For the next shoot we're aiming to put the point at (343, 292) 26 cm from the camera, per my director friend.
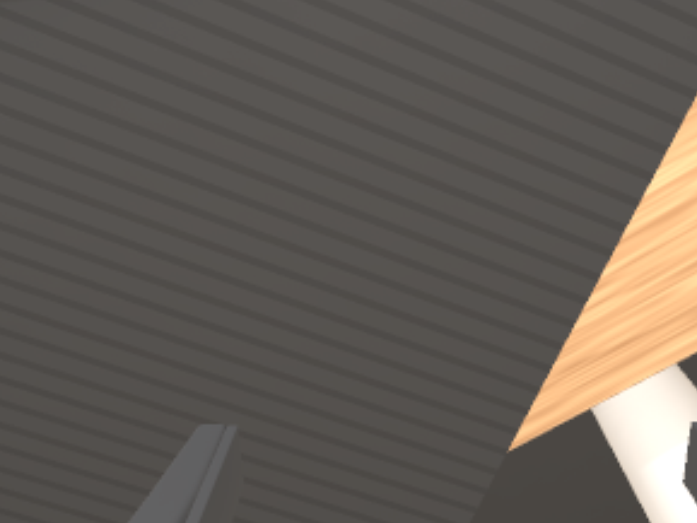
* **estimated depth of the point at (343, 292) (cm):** 27.8
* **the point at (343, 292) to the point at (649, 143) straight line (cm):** 12.6
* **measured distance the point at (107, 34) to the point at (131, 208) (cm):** 6.1
